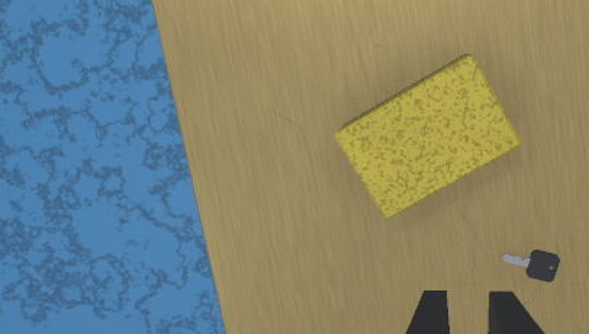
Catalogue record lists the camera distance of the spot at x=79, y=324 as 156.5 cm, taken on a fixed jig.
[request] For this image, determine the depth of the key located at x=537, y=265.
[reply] 43.5 cm.
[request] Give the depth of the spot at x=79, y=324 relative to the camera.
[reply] 156.5 cm.
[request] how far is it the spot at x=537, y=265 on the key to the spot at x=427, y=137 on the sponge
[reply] 13.5 cm.
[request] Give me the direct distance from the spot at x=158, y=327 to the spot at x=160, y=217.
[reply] 26.5 cm.
